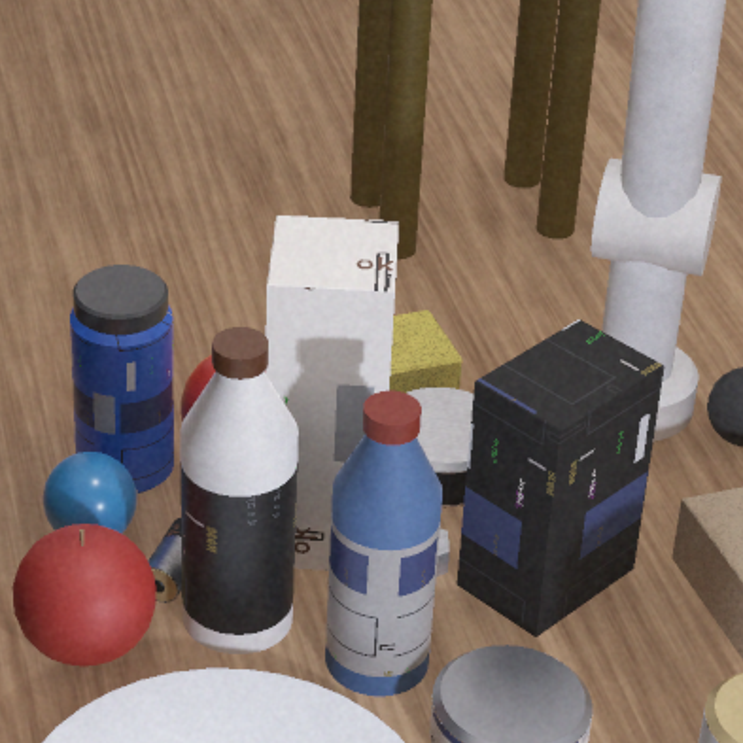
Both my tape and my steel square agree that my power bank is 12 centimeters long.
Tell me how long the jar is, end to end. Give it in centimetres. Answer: 12.5 centimeters
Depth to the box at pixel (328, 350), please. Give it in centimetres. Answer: 121 centimeters
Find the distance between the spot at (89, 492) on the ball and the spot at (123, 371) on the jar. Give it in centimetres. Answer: 7.5 centimeters
